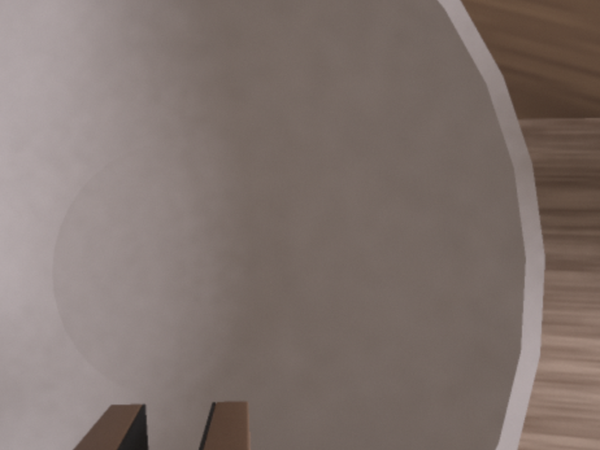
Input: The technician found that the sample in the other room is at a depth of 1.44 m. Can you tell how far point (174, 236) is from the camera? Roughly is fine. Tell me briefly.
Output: The depth at point (174, 236) is 0.17 m.
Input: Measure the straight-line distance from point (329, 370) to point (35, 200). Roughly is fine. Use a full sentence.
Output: Measured point to point, point (329, 370) and point (35, 200) are 0.1 m apart.
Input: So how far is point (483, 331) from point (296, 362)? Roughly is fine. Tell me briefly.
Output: The 3D distance between point (483, 331) and point (296, 362) comes to 0.06 m.
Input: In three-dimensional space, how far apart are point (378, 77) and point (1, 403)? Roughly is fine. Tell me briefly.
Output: Point (378, 77) and point (1, 403) are 0.14 m apart.
